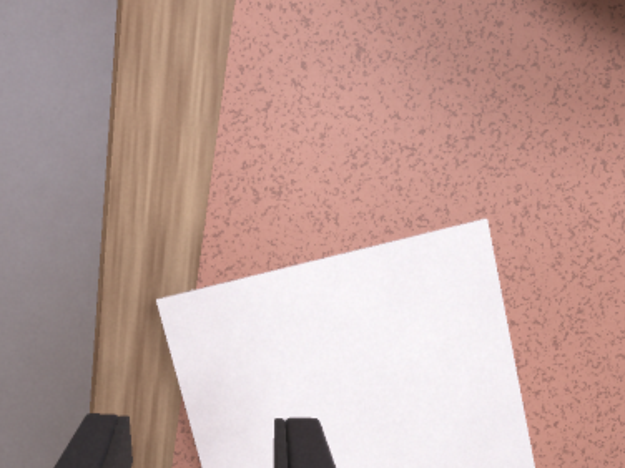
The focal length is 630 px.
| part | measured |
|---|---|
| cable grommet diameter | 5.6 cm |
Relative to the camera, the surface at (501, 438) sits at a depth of 21.9 cm.
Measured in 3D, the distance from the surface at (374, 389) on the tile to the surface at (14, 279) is 106.4 cm.
